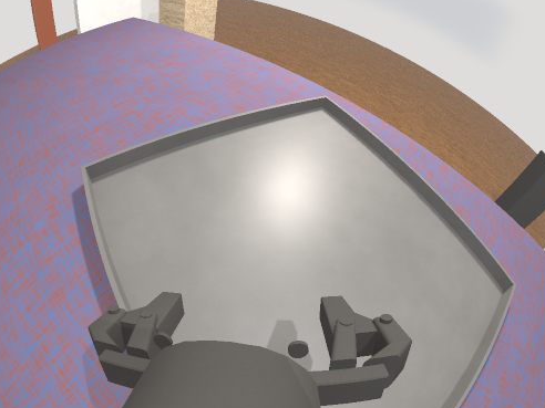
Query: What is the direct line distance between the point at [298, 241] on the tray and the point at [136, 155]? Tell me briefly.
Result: Around 0.147m.
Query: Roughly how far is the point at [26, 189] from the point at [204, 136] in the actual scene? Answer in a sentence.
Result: My estimate is 0.18m.
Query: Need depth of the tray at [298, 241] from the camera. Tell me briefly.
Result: About 0.181m.
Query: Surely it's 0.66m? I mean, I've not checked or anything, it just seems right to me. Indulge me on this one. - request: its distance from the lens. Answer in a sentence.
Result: I'd estimate 0.181m.
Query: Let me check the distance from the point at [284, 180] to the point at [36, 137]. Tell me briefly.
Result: Close to 0.276m.
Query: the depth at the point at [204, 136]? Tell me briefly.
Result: Maybe 0.23m.
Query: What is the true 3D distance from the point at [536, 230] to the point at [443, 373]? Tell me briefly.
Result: approx 2.547m
